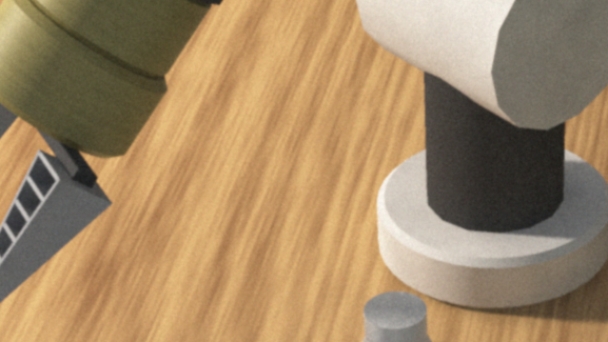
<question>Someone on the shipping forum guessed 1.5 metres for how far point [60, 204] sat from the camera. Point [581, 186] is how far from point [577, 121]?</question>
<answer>0.134 metres</answer>
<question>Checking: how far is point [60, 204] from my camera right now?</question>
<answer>0.912 metres</answer>
